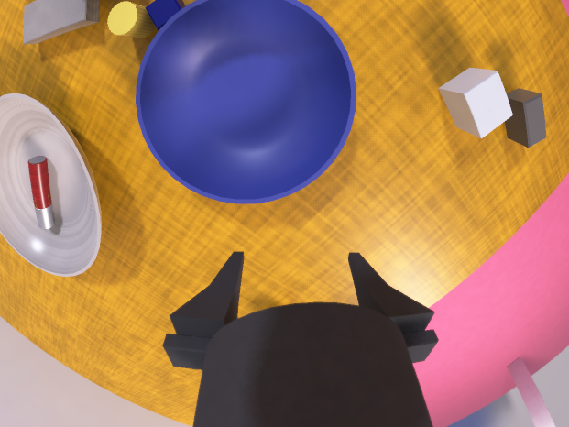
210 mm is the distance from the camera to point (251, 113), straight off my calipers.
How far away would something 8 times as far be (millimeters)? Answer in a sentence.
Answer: That would be 1680 mm.
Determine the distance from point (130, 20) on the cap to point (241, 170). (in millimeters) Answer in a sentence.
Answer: Measured in 3D, the distance from point (130, 20) on the cap to point (241, 170) is 148 mm.
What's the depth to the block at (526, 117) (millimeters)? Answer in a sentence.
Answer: Measured from the camera, the block at (526, 117) is 172 mm away.
